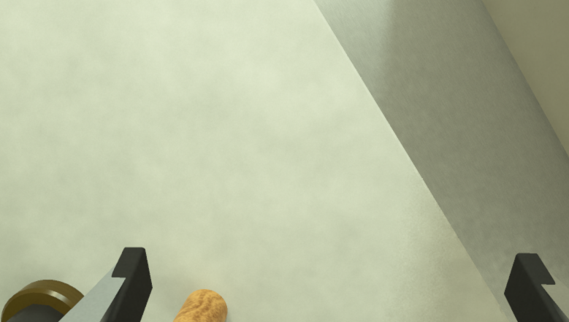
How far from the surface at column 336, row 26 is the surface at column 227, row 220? 658 mm
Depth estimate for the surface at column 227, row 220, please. 434 mm
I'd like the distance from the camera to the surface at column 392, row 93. 1000 mm
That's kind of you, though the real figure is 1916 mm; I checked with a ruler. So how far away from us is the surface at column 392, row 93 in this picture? 1916 mm
